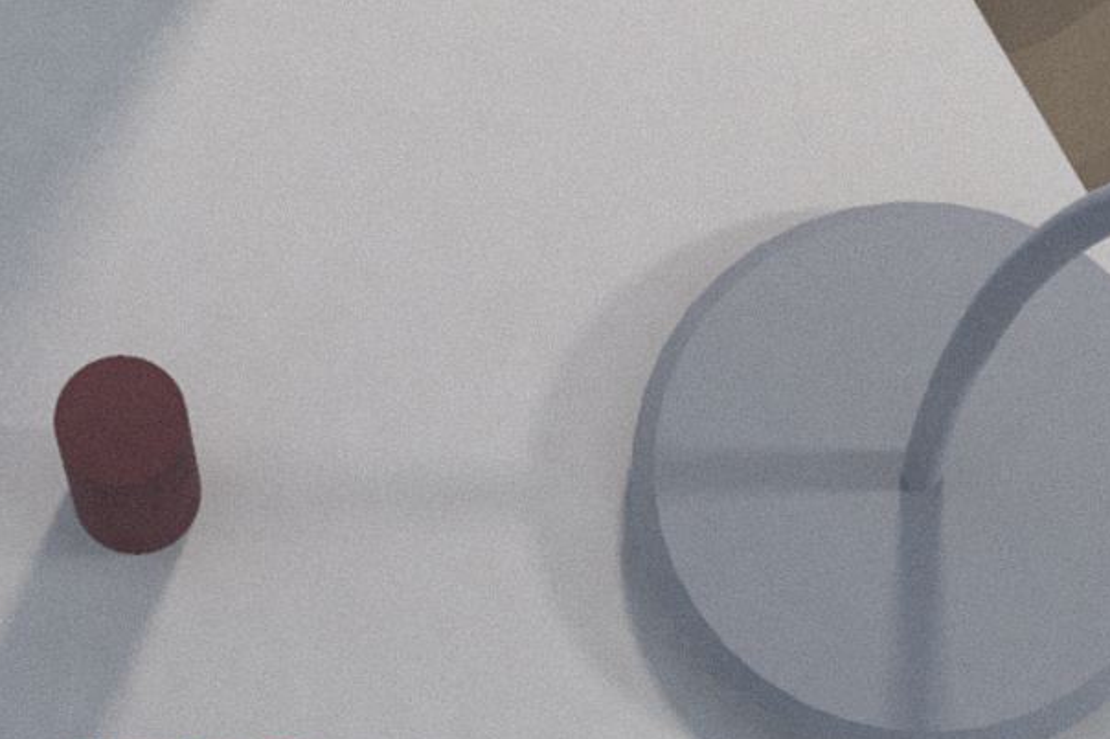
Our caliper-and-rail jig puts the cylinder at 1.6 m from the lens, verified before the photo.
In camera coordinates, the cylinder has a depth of 1.6 m.
